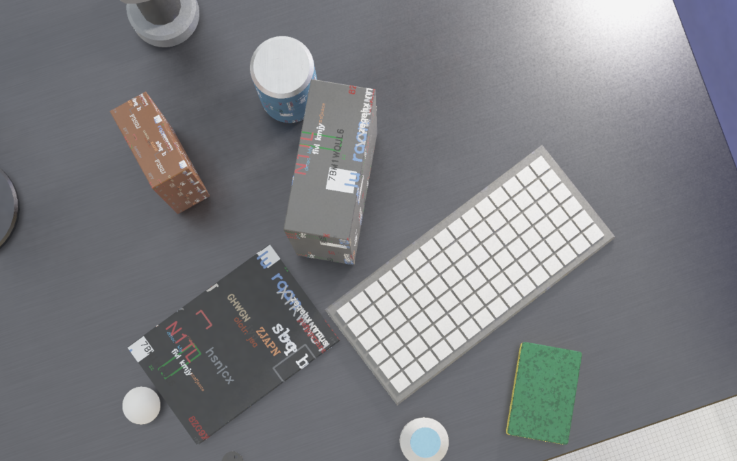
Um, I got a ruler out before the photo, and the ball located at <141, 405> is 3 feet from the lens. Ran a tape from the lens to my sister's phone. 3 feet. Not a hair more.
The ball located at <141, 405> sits 3 feet from the camera.
